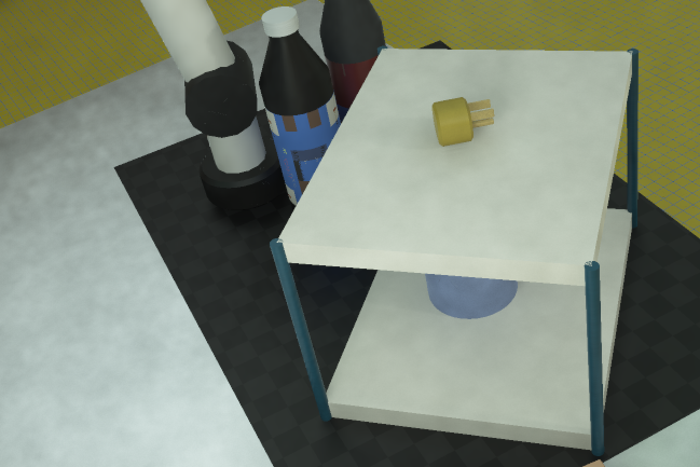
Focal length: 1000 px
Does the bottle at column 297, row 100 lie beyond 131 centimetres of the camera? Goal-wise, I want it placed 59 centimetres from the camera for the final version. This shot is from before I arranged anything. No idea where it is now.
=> No
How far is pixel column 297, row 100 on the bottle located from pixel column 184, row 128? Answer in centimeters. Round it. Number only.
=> 29
